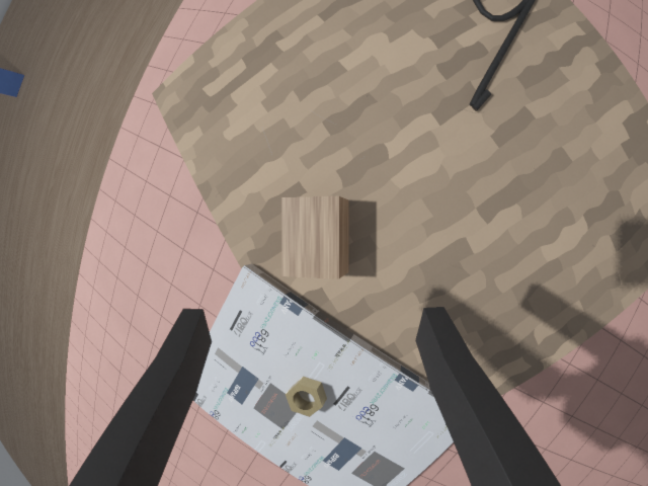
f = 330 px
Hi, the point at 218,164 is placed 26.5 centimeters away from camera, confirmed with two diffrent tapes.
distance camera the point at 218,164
26.5 centimeters.
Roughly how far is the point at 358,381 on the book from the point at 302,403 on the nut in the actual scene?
4.8 centimeters.
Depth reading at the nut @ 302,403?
23.4 centimeters.
